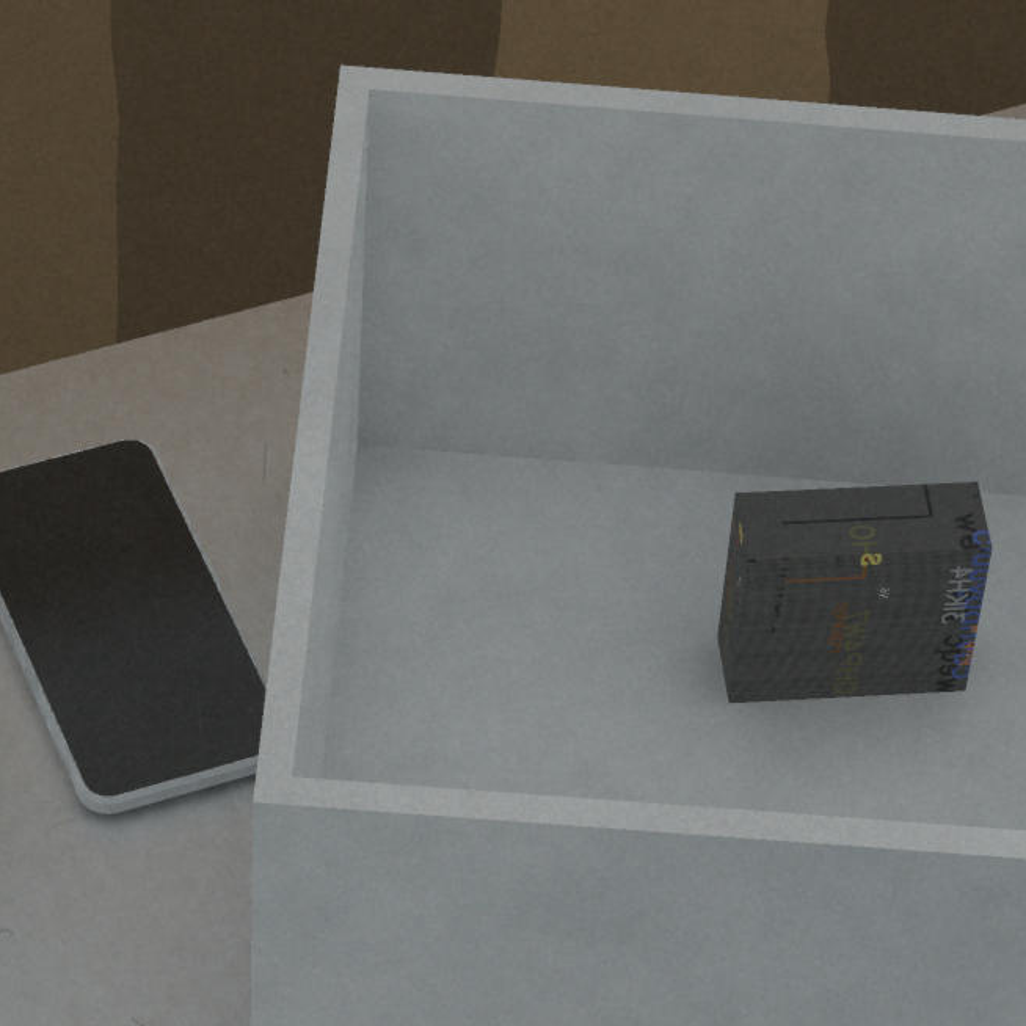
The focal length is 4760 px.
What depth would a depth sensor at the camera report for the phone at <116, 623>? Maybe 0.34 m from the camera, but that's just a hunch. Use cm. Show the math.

Physical size ≈ 7.3 cm
Edges: (21, 666), (217, 579)
Size in the image = √((217 - 21)² + (666 - 579)²) = 214 px
Distance from the camera = focal length × physical size / size in the image = 4760 × 7.3 / 214 = 162.4 cm
